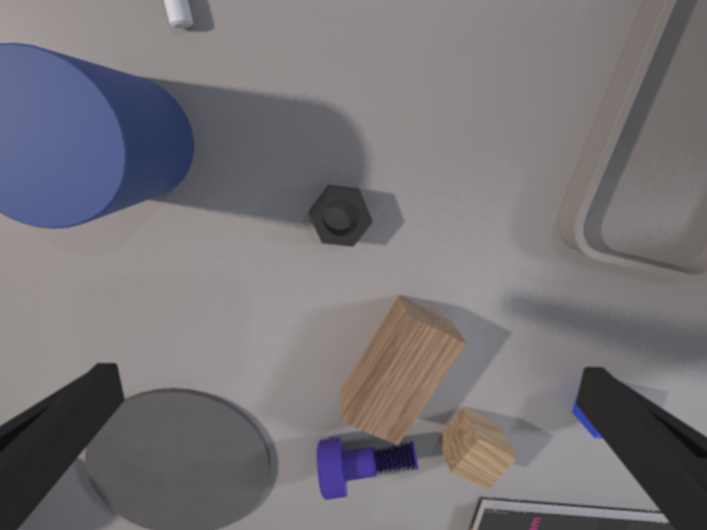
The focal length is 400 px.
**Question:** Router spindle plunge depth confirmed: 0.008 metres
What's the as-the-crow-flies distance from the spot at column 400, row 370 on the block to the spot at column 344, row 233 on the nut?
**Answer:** ~0.071 metres.

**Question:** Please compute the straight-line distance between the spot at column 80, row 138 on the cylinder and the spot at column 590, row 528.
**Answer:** ~0.343 metres.

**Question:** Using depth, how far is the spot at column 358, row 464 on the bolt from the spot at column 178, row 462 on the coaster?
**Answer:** ~0.104 metres.

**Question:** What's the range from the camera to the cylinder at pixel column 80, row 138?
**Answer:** ~0.119 metres.

